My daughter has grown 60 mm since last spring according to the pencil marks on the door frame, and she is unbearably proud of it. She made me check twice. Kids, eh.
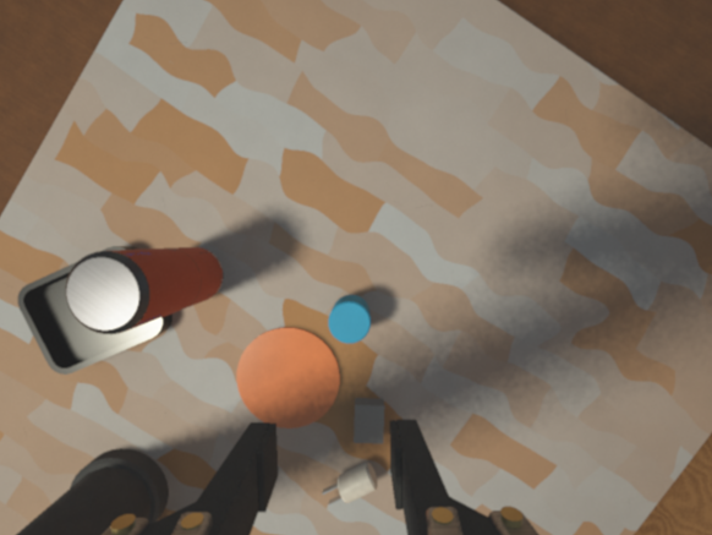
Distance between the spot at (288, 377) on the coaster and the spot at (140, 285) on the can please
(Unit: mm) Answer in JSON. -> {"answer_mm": 179}
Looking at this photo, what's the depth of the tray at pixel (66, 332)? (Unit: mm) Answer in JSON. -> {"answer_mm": 371}
